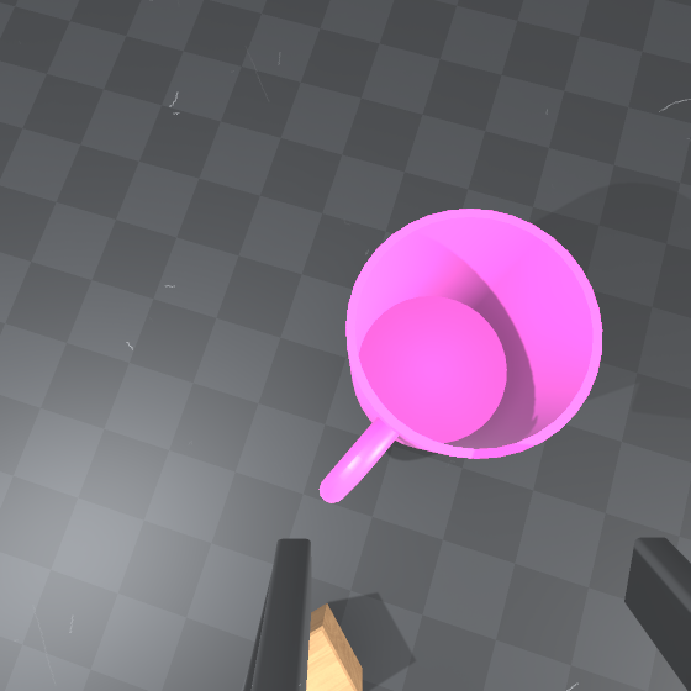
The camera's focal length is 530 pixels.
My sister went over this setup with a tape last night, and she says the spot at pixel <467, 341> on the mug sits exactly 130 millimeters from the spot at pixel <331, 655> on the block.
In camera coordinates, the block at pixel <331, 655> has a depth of 185 millimeters.
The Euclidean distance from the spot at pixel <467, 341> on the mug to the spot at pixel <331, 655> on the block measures 130 millimeters.
